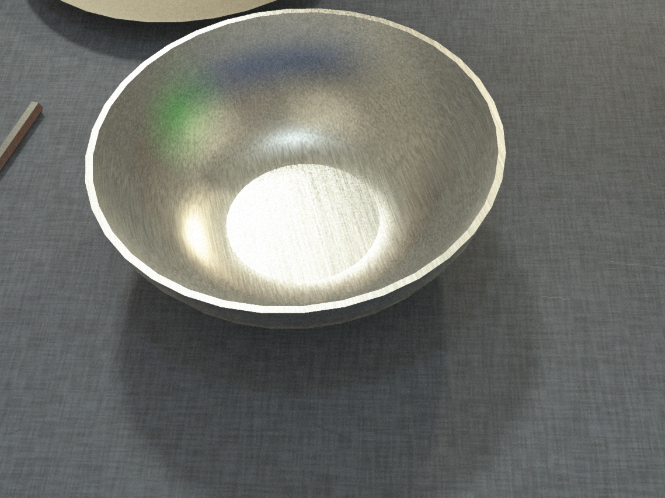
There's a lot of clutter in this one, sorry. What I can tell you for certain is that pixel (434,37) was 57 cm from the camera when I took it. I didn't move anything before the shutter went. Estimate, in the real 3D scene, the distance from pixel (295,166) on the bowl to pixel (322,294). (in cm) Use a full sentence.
The Euclidean distance from pixel (295,166) on the bowl to pixel (322,294) measures 8.3 centimetres.
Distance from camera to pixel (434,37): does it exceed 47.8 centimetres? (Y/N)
Y
